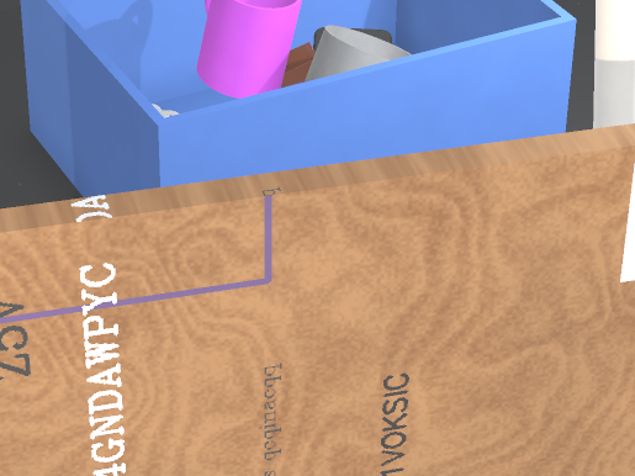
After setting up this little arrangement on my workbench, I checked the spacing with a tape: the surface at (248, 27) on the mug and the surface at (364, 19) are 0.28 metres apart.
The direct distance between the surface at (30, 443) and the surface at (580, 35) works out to 1.2 metres.
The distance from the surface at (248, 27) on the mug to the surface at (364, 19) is 0.28 metres.
